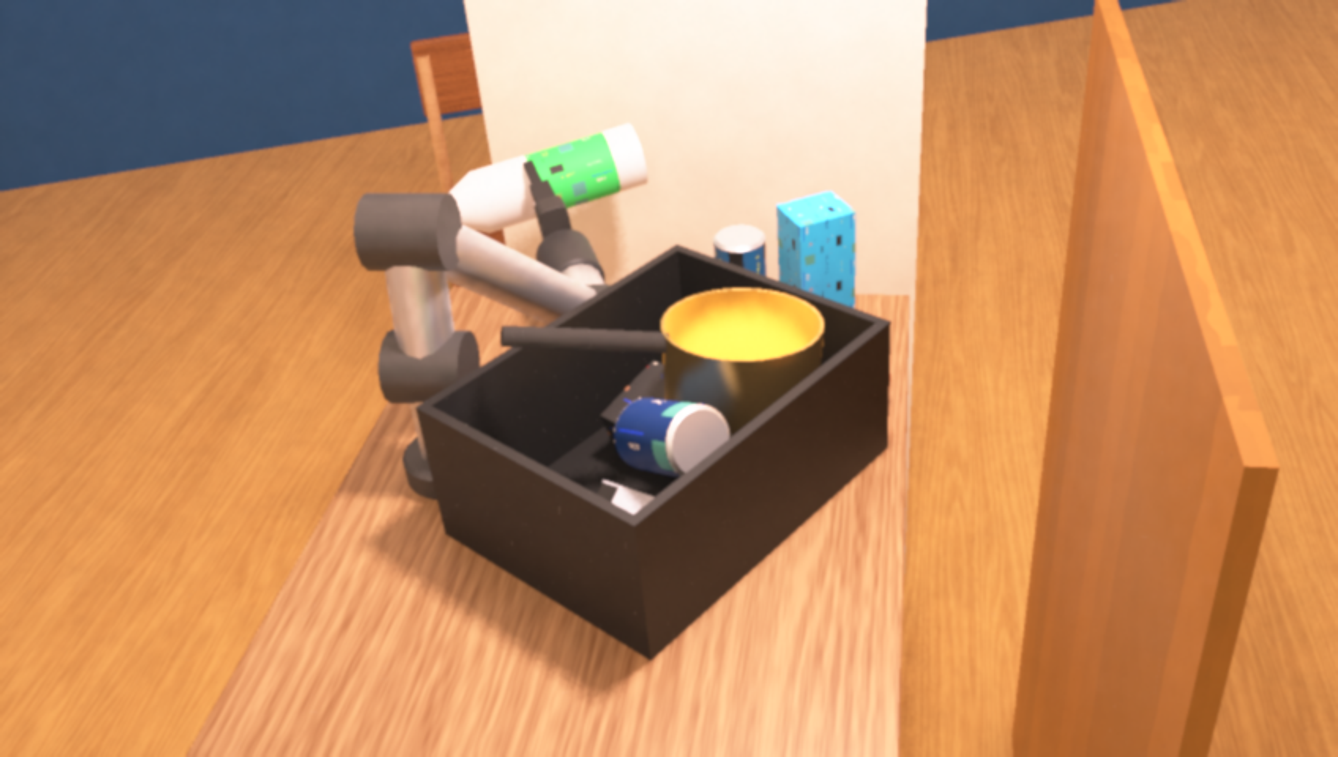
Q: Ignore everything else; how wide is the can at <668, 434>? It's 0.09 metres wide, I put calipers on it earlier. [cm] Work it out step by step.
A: Actual span = 9.0 cm (your figure)
So the width is 9.0 cm.
